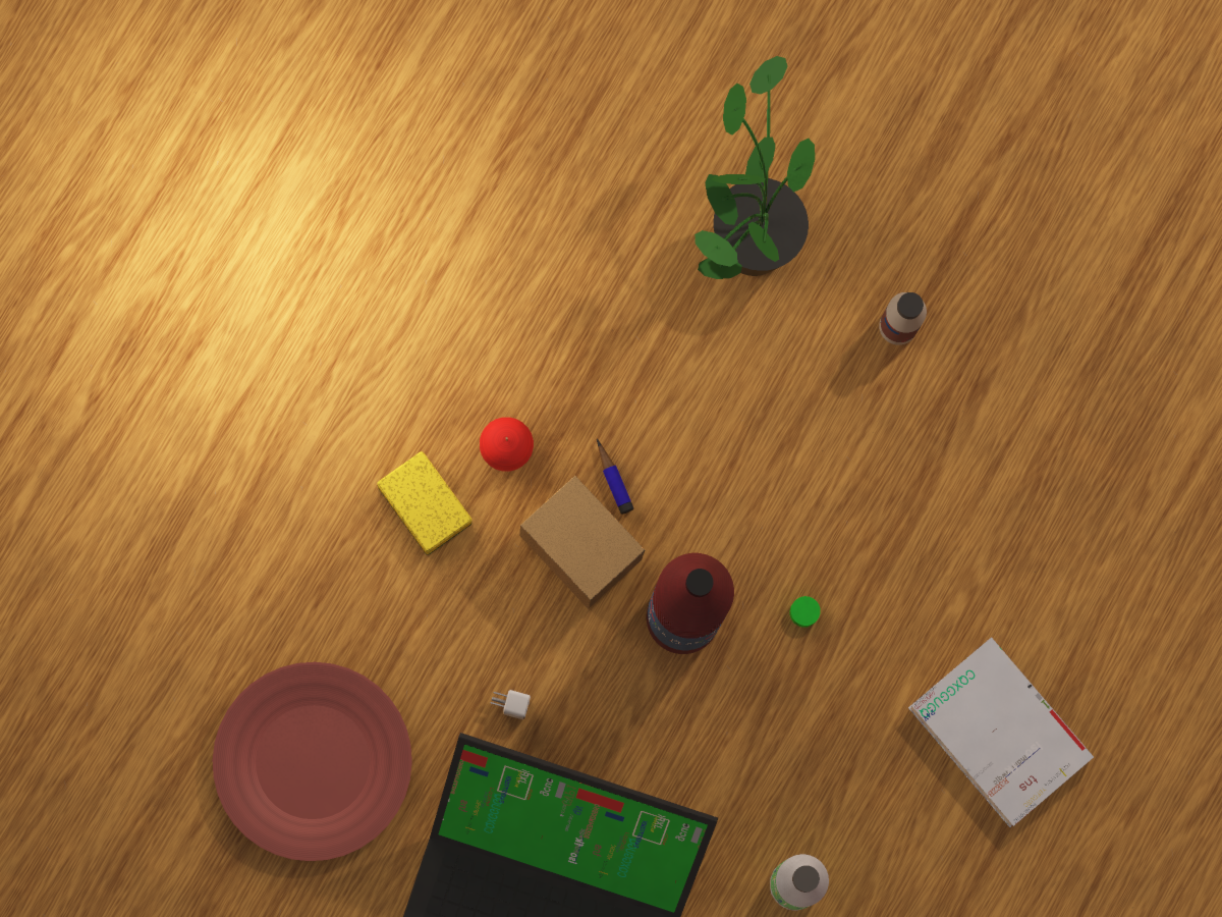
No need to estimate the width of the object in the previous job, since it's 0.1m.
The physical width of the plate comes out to 0.2m.
